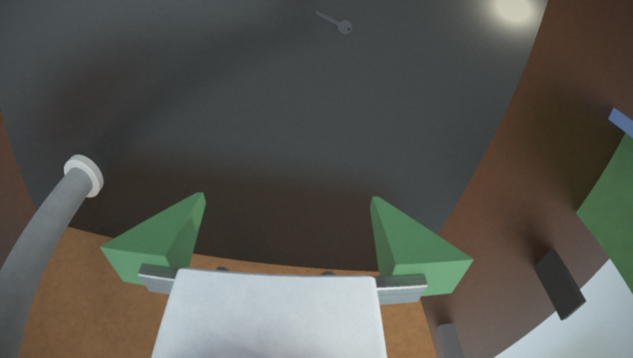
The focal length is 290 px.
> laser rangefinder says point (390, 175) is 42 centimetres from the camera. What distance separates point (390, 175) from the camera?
42 centimetres
